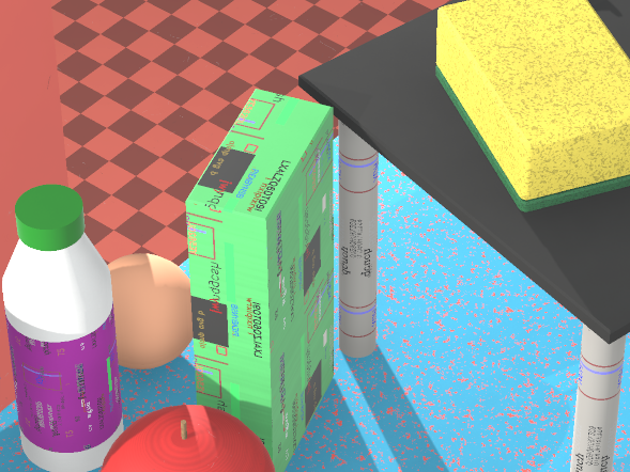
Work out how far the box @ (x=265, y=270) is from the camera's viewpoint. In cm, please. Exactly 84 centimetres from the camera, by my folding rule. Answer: 84
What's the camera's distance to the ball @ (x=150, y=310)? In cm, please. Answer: 93
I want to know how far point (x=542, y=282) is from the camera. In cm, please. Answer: 81.1
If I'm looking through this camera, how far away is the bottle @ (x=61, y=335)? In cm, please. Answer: 87.4
